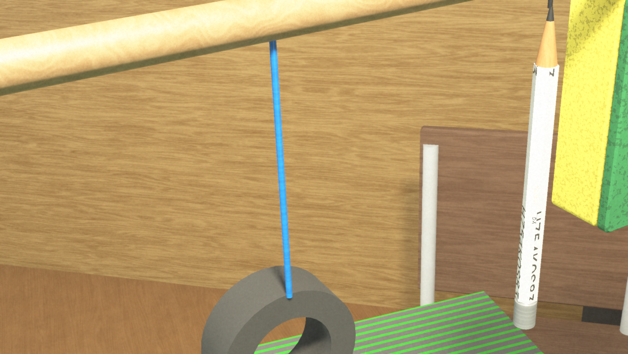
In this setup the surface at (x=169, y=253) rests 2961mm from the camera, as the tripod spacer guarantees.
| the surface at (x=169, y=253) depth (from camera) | 2961mm |
